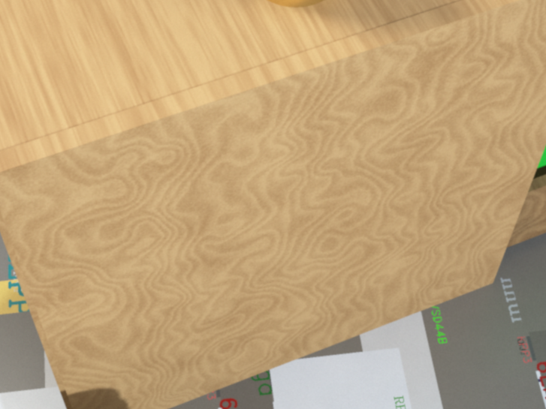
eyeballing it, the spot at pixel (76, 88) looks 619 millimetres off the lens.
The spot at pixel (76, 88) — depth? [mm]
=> About 513 millimetres.
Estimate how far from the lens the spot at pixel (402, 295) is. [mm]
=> About 786 millimetres.
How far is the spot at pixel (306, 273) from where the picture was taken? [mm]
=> About 695 millimetres.
